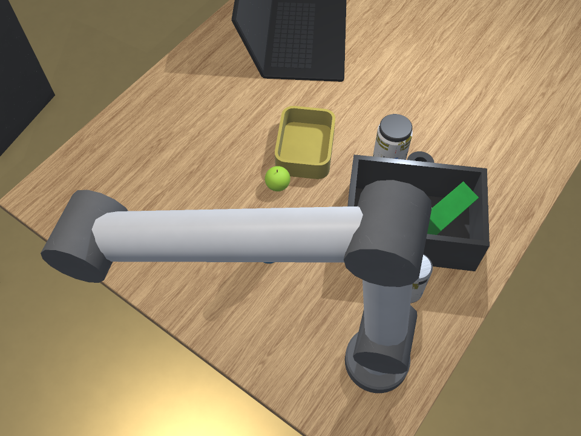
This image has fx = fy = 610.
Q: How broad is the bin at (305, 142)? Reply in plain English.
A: Measured across, the bin at (305, 142) comes to 0.5 feet.
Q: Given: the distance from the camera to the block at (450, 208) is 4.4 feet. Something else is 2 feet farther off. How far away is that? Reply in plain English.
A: It works out to 6.4 feet.
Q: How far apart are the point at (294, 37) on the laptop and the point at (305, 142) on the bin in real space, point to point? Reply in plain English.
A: The direct distance between the point at (294, 37) on the laptop and the point at (305, 142) on the bin works out to 1.2 feet.
